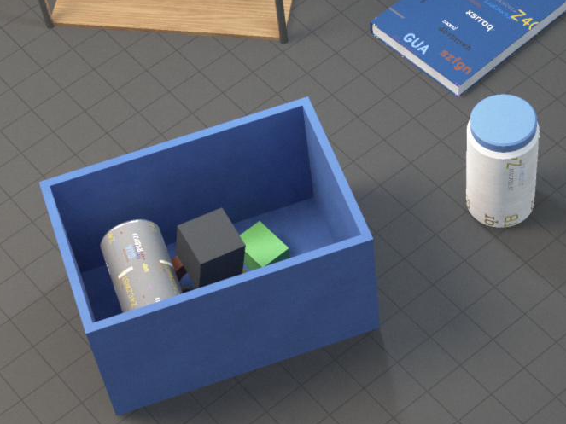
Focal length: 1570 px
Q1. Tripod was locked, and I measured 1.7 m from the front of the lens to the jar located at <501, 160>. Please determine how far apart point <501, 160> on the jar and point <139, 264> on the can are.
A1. It comes to 0.4 m.

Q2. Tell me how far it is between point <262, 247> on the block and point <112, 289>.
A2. 0.18 m

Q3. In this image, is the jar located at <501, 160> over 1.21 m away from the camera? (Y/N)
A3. Y.

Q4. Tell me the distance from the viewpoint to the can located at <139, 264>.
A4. It's 1.67 m away.

